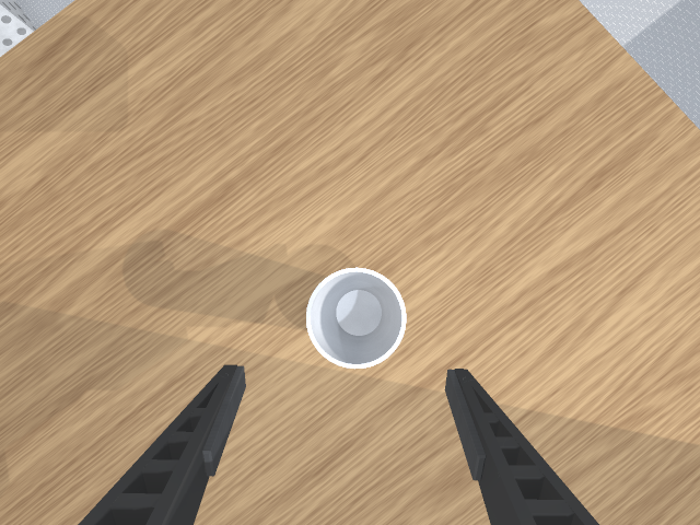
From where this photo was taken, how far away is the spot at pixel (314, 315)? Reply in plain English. That's 29.4 centimeters.
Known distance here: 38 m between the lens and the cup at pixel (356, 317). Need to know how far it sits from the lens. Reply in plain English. It looks closer to 37.8 centimeters, so I'd double-check that 38 m.
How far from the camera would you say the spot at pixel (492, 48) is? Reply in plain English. Depth: 39.9 centimeters.
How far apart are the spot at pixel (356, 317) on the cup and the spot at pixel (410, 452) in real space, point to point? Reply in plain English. Just about 12.9 centimeters.
